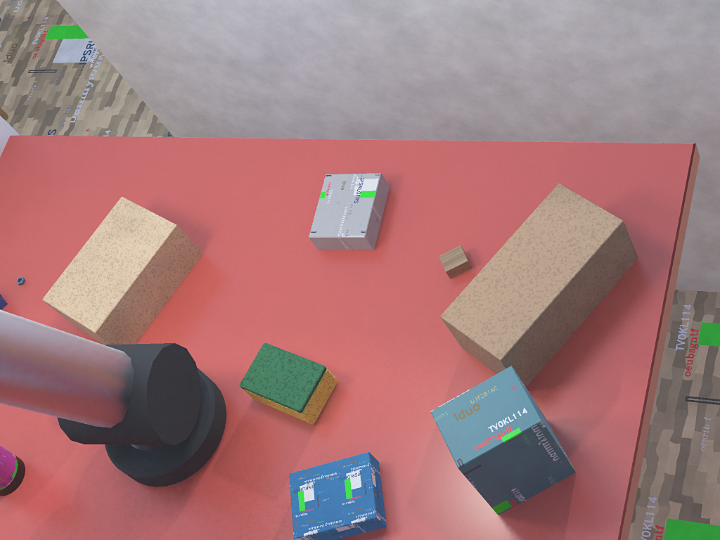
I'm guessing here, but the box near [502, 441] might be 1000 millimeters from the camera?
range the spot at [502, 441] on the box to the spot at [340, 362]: 302 millimeters
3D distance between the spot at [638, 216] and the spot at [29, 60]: 2158 millimeters
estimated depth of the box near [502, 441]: 1118 millimeters
